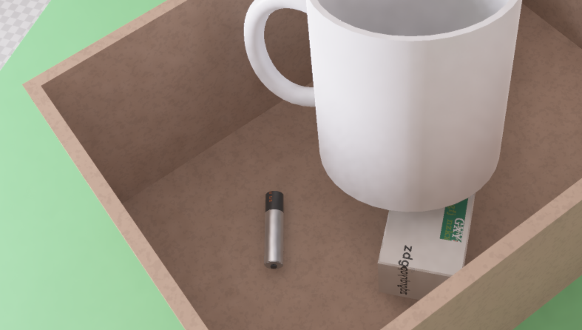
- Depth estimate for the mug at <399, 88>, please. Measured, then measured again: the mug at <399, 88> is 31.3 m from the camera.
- Roughly 31.3 cm. The 31.3 m figure must have the wrong number or unit.
